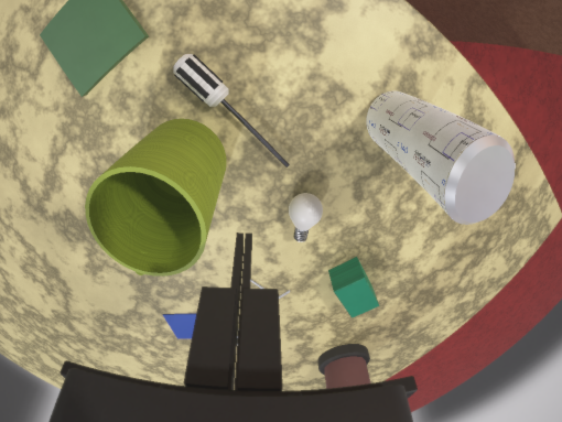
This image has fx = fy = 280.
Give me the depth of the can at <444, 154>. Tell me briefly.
About 128 mm from the camera.
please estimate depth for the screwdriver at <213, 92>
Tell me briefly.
196 mm, roughly.
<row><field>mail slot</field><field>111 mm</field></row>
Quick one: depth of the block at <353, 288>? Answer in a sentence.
I'd say 295 mm.
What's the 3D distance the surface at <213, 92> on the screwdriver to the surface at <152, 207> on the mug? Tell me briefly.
Around 111 mm, point to point.
